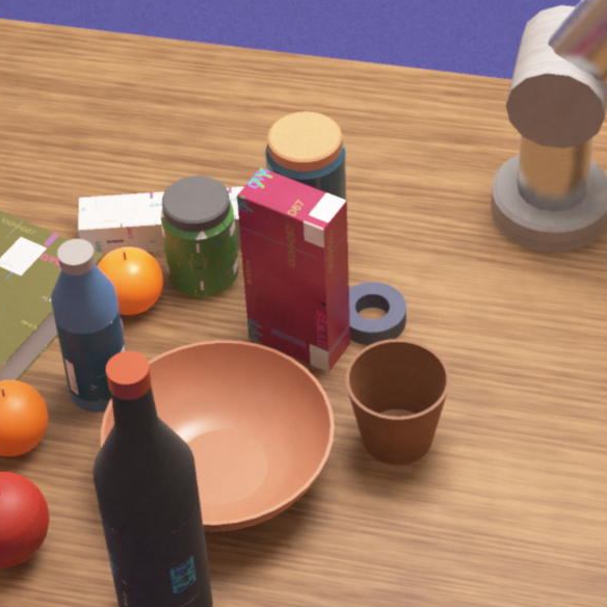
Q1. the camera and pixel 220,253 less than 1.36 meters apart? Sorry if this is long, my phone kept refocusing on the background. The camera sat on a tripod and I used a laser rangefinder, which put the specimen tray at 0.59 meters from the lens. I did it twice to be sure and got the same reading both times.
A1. Nope

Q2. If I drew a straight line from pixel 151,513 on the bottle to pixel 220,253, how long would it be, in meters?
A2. 0.4

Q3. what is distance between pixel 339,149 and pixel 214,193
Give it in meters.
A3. 0.12

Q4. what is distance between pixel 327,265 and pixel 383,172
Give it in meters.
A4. 0.3

